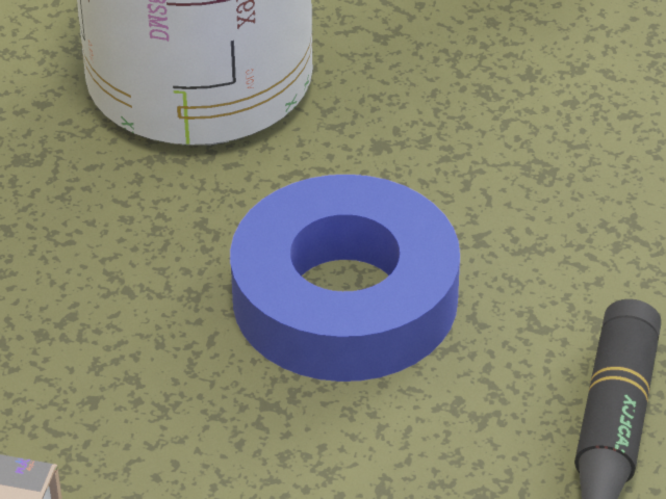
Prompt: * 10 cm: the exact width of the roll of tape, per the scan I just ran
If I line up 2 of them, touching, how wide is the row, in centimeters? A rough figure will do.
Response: 20 cm

